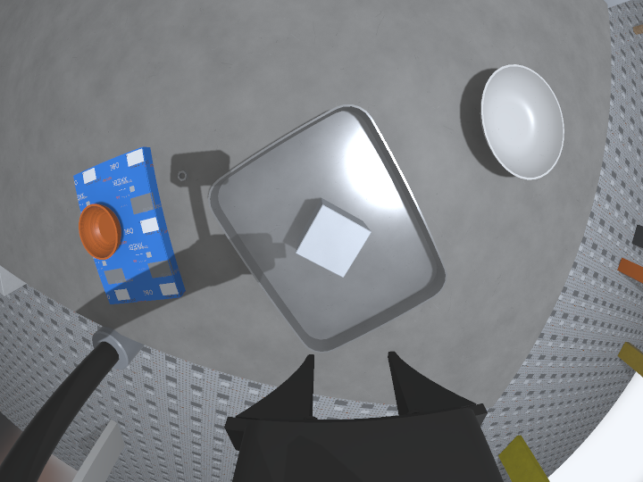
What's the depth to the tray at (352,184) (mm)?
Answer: It's about 356mm away.
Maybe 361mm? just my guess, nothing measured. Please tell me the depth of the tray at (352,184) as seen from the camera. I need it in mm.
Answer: About 356mm.
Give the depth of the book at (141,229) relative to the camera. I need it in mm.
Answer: Roughly 346mm from the viewpoint.
